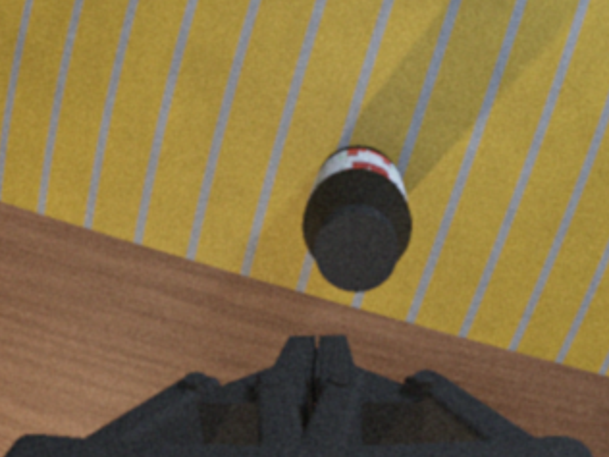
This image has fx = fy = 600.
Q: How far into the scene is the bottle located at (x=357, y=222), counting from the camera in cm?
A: 20.9 cm
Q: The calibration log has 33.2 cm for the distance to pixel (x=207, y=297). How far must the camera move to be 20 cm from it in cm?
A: 13.2 cm
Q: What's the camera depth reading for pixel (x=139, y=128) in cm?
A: 30.8 cm
